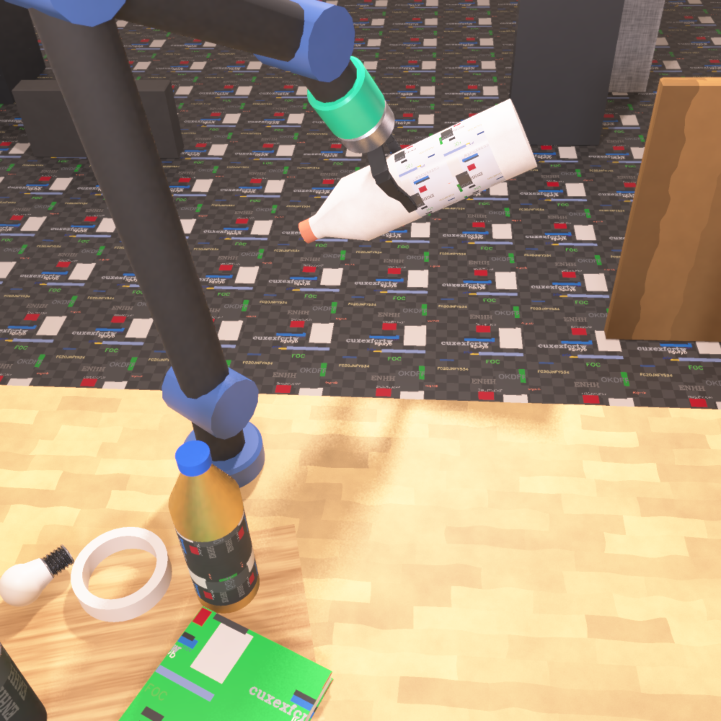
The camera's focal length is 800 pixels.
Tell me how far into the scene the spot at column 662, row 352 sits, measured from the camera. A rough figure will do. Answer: ~204 centimeters
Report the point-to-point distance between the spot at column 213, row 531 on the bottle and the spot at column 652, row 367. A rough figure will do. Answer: ~155 centimeters
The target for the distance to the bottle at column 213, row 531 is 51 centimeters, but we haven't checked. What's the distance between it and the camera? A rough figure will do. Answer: ~72 centimeters
